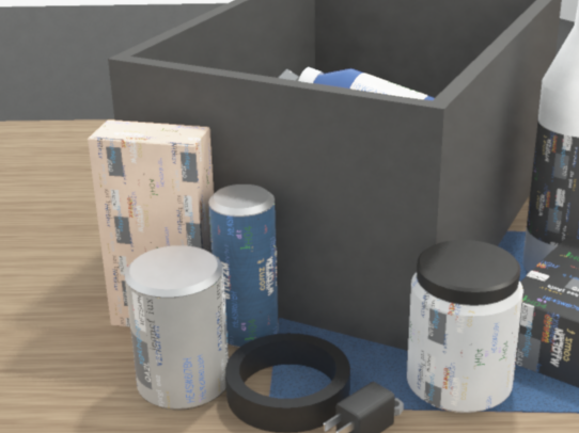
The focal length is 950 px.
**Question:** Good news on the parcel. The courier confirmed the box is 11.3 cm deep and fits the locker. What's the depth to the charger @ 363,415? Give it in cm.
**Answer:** 68.1 cm.

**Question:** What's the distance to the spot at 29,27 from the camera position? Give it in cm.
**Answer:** 489.2 cm.

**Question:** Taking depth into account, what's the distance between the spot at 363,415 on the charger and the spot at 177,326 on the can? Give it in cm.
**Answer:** 15 cm.

